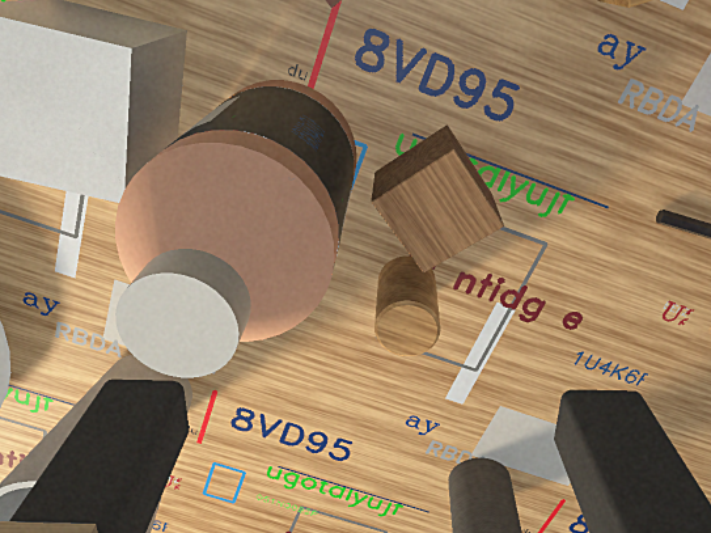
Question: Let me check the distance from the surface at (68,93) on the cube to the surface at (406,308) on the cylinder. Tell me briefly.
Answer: About 150 millimeters apart.

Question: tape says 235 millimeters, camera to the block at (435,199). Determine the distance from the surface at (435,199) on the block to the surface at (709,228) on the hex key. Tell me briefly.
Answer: It comes to 132 millimeters.

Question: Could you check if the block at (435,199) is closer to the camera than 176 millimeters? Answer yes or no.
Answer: no

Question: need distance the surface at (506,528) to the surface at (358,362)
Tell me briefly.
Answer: 112 millimeters

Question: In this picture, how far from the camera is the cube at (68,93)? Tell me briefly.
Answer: 207 millimeters from the camera.

